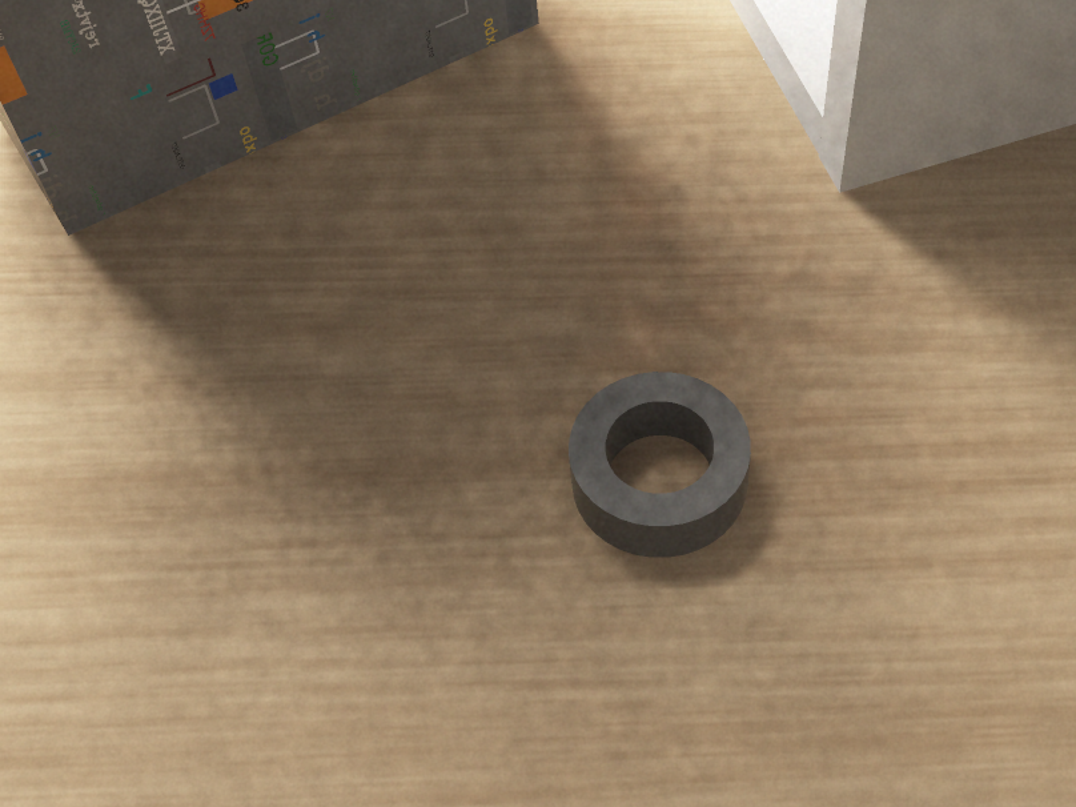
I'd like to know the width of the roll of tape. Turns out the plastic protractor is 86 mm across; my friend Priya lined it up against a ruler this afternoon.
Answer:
It measures about 52 mm.
